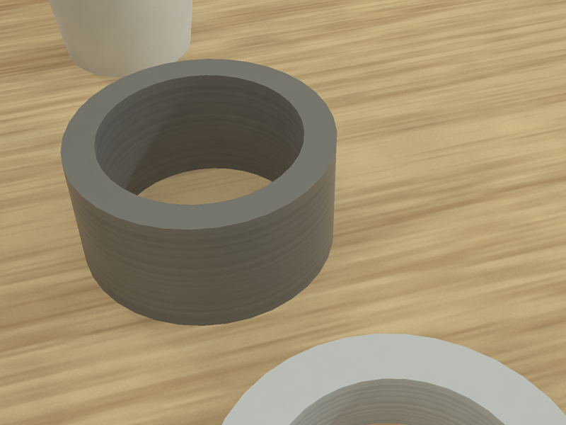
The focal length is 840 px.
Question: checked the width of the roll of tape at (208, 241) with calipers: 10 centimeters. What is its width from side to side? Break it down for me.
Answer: Real size ≈ 10.0 cm (your figure)
No estimate is needed, so the answer is 10.0 cm.
